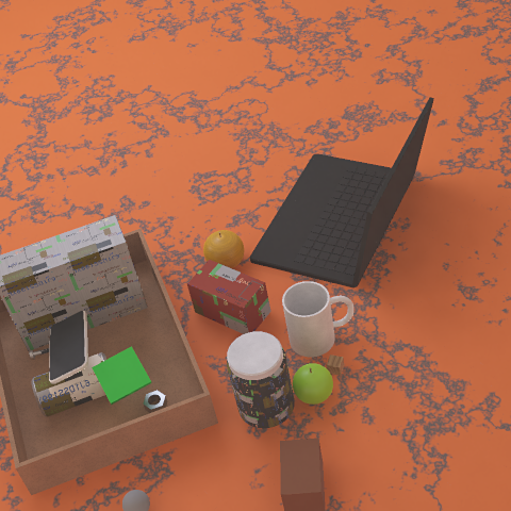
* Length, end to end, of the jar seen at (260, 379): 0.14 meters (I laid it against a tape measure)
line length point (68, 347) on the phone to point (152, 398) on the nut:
0.15 meters
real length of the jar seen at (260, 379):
0.14 meters
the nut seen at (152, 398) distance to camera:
1.42 meters
